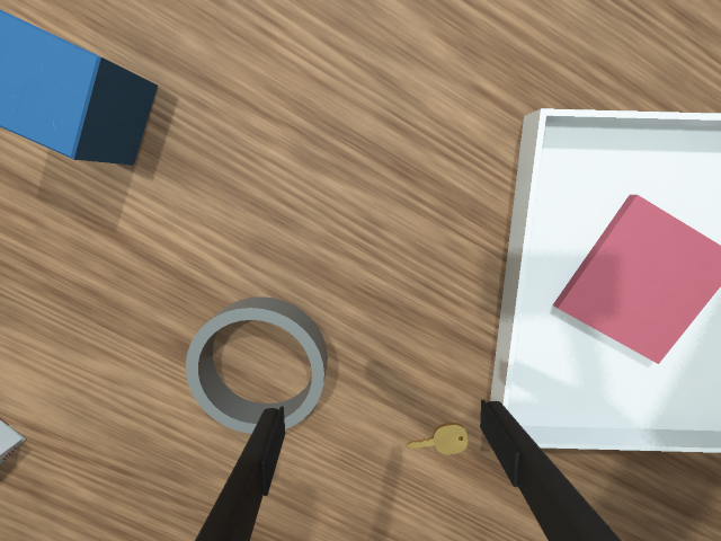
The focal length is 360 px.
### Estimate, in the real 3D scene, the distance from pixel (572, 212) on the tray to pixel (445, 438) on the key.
0.186 metres

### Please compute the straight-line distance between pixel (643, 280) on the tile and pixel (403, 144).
0.182 metres

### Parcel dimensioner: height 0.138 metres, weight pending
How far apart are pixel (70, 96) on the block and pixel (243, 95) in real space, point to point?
0.088 metres

